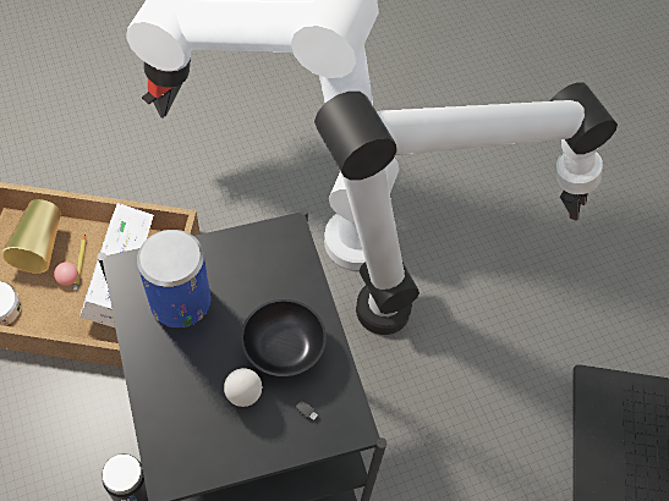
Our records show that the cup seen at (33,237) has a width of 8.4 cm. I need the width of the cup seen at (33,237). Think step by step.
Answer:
Actual size: about 8.4 cm, as given
Answer: 8.4 cm
